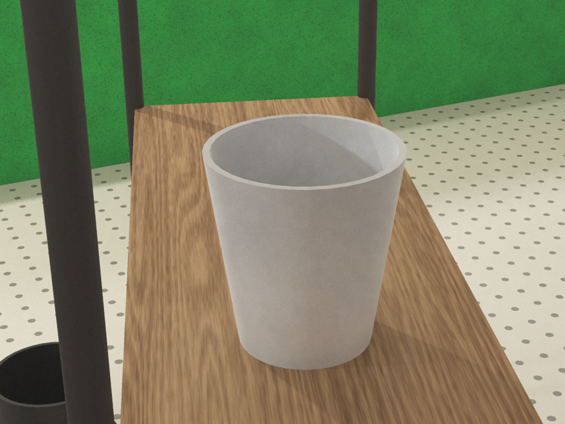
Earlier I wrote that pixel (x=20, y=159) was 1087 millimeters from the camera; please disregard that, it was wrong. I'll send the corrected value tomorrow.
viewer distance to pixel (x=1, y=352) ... 1001 millimeters
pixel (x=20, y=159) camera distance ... 1346 millimeters
